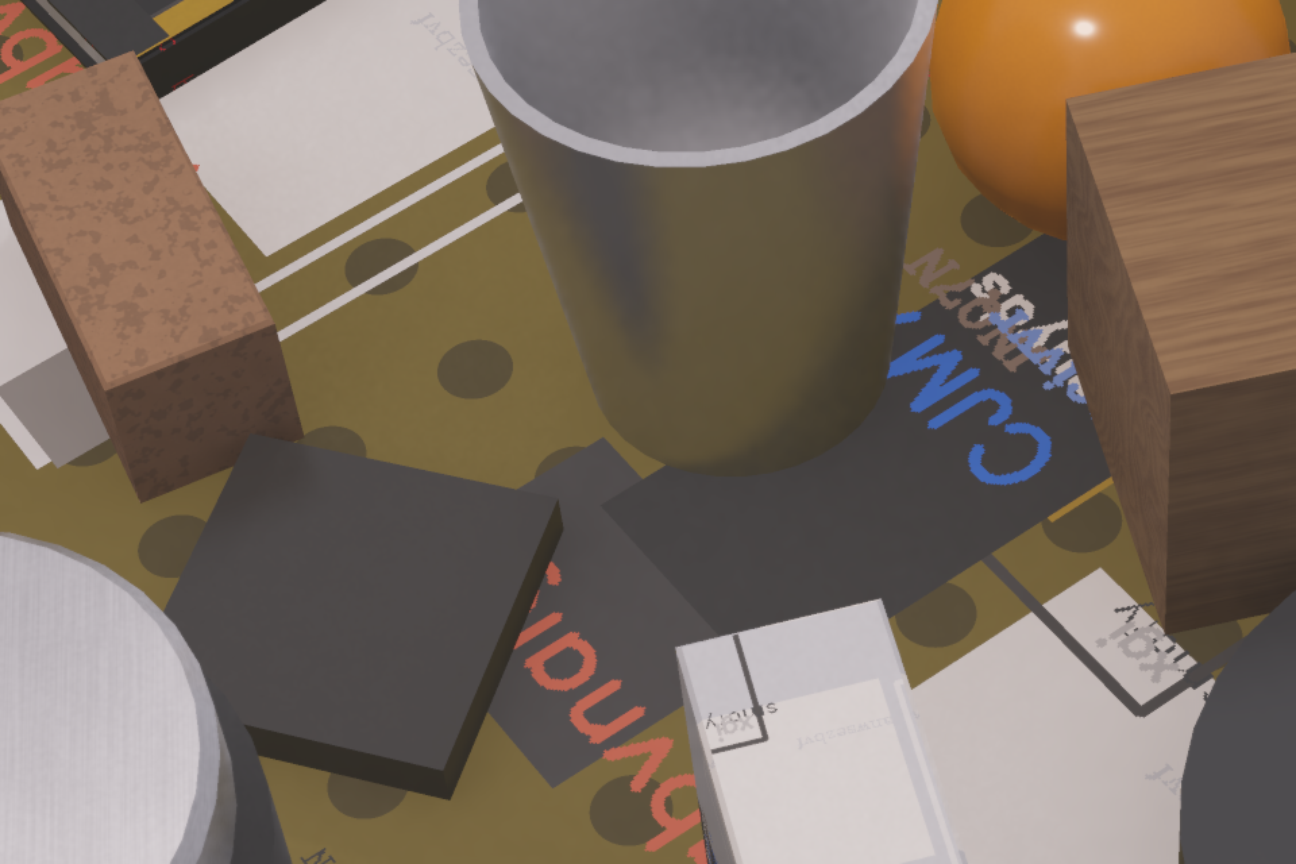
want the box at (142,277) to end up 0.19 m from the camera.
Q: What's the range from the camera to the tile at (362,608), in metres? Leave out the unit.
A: 0.634
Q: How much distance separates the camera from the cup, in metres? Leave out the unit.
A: 0.596
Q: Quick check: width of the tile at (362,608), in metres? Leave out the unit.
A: 0.057
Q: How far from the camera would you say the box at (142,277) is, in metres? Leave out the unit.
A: 0.652
